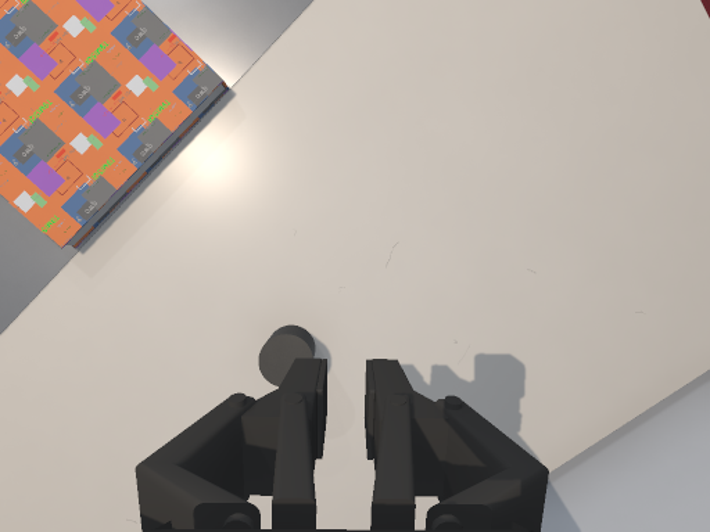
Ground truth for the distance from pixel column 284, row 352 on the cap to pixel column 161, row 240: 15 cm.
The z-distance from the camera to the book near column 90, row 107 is 27 cm.
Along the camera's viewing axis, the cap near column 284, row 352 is 27 cm out.
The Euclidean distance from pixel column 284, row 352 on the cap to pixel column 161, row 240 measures 15 cm.
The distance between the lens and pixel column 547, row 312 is 32 cm.
